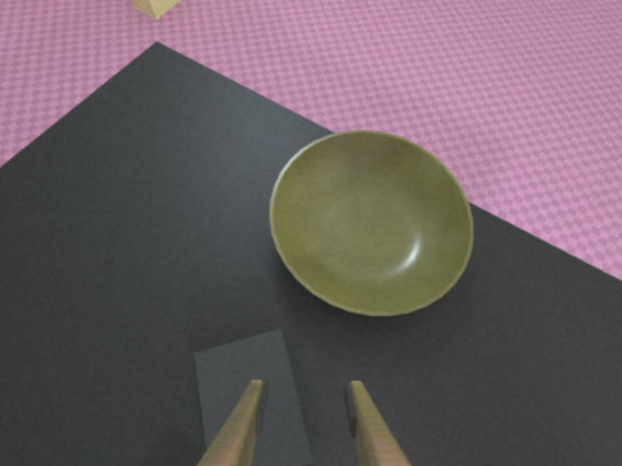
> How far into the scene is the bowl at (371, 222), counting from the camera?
The camera is 31.7 centimetres from the bowl at (371, 222).
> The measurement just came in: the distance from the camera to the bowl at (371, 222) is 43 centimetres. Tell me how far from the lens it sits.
No need to estimate: it's 43 centimetres.
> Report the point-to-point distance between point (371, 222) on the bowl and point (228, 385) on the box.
I get 24.2 centimetres.
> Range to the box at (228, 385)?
31.9 centimetres from the camera.
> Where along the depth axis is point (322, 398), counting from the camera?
It's 35.6 centimetres away.
